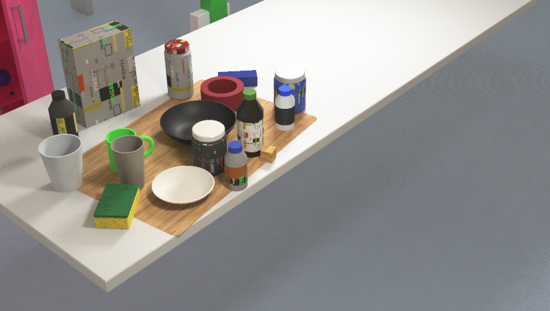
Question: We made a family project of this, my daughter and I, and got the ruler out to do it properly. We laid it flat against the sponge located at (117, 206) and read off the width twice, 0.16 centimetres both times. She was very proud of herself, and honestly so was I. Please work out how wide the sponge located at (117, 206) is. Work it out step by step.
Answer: 0.16 centimetres can't be right, so I'll go by the picture.
Distance ~ 147.5 cm
Endpoints: (97, 205), (136, 206)
Apparent size = sqrt((136 - 97)**2 + (206 - 205)**2) = 39 px
Focal length ~ 730 px
True size = distance * apparent size / focal length = 147.5 * 39 / 730 = 7.9 cm
